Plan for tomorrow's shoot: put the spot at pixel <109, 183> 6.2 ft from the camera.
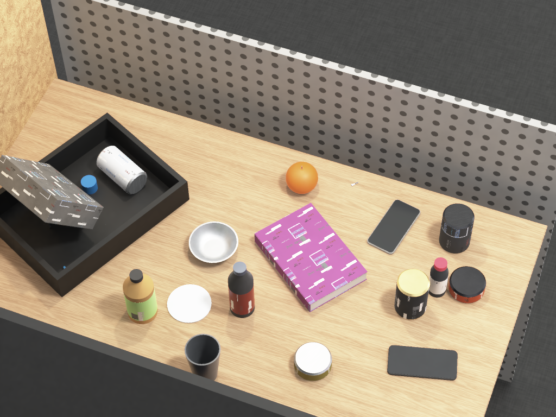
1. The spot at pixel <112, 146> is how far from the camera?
roughly 11 ft
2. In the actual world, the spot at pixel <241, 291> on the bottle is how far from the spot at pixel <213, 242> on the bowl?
roughly 0.8 ft
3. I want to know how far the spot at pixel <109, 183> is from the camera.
roughly 11 ft
